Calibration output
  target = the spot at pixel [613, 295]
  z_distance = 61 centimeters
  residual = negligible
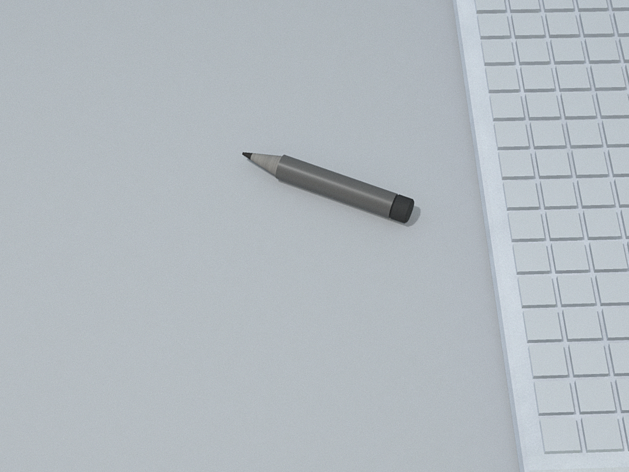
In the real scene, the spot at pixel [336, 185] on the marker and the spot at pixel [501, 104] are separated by 9 centimeters, point to point.
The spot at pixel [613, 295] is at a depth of 61 centimeters.
